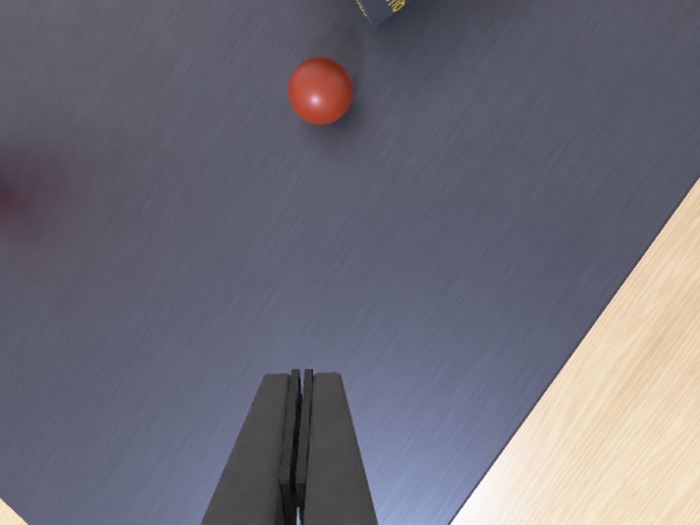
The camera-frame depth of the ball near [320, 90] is 12.7 in.
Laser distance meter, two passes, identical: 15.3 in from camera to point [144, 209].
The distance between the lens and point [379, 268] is 13.7 in.
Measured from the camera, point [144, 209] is 15.3 in away.
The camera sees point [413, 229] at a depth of 13.6 in.
